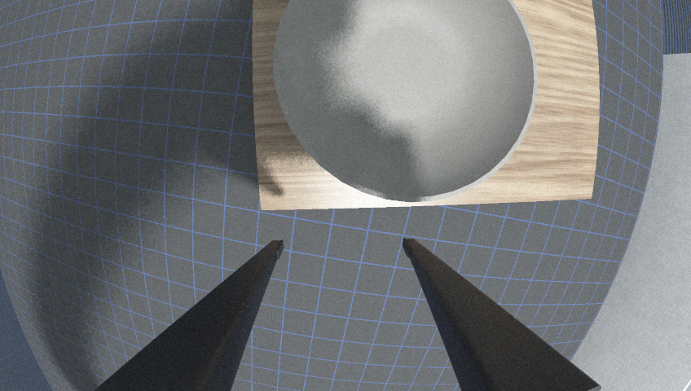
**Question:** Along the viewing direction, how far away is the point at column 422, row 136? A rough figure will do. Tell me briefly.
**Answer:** 20 cm from the camera.

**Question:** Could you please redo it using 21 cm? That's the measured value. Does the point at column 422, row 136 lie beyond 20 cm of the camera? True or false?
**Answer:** true

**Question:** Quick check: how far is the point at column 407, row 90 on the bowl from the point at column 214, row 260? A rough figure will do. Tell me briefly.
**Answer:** 21 cm

